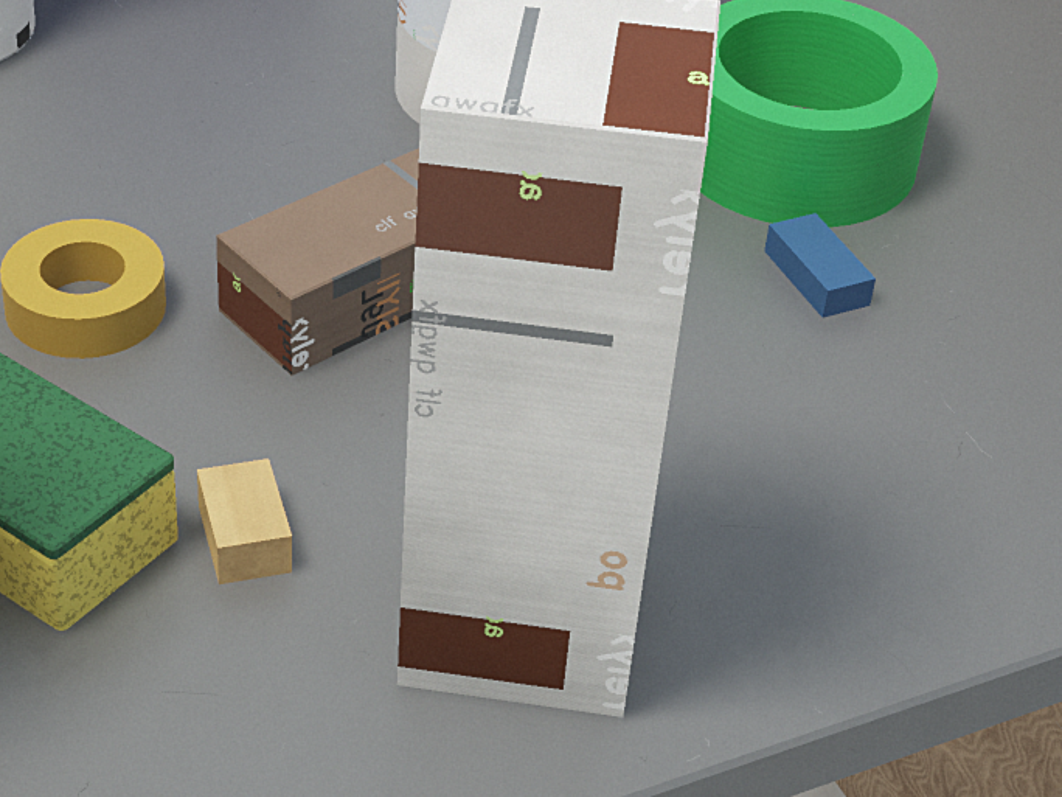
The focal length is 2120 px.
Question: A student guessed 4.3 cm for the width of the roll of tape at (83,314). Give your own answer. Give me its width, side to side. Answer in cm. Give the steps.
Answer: Distance ~ 78.6 cm
Edges: (4, 298), (163, 279)
Span in the image = sqrt((163 - 4)**2 + (298 - 279)**2) = 160 px
Real span = distance * span in the image / focal length = 78.6 * 160 / 2120 = 5.9 cm
